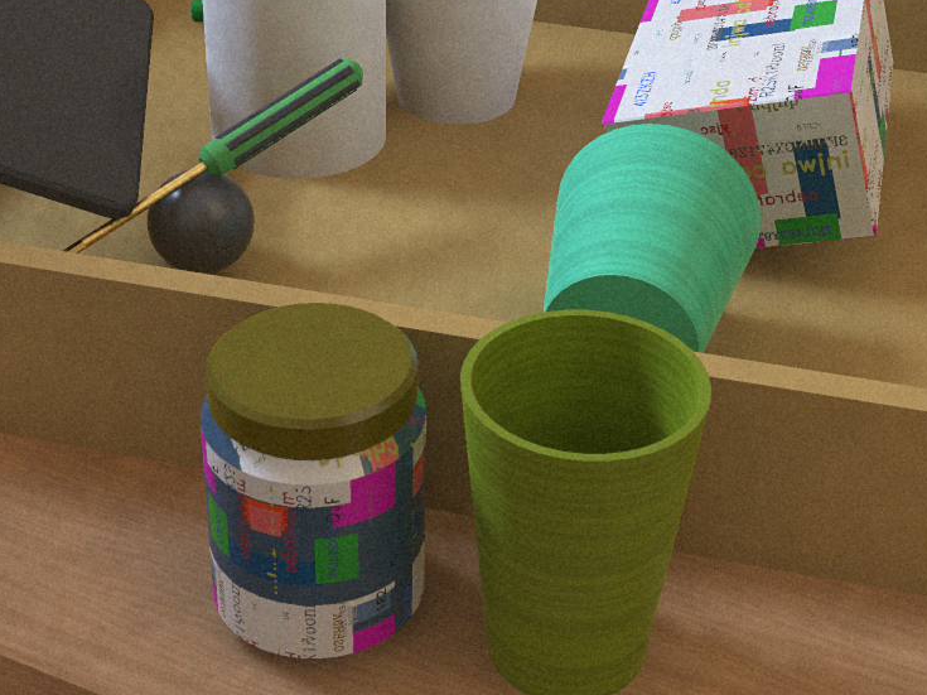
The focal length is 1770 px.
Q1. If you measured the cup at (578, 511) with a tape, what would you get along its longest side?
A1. 11.7 centimetres

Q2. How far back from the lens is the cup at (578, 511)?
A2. 48.7 centimetres

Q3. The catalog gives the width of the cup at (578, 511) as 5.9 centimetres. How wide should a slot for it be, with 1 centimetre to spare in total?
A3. 6.9 centimetres

